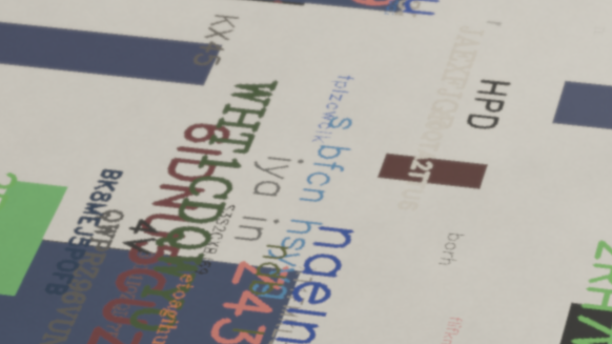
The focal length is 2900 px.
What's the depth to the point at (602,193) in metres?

0.43 m

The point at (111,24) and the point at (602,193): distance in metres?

0.09 m

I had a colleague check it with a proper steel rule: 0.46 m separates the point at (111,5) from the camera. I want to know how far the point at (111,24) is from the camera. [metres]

0.46 m

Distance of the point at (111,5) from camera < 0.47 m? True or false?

true

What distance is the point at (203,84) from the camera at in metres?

0.44 m

